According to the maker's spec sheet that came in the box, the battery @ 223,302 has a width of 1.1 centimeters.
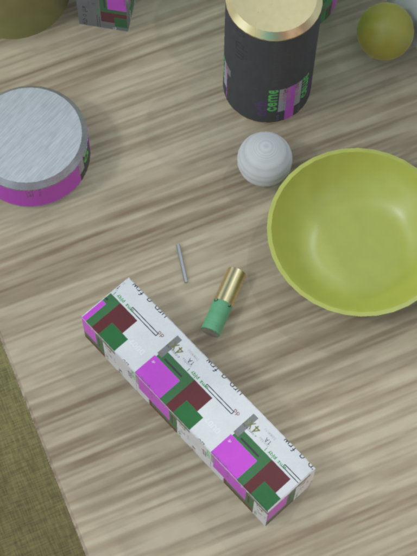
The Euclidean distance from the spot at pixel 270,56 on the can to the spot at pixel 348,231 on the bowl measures 11.4 centimeters.
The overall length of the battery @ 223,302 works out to 4.2 centimeters.
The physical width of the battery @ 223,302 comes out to 1.1 centimeters.
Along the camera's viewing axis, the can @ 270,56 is 80.4 centimeters out.
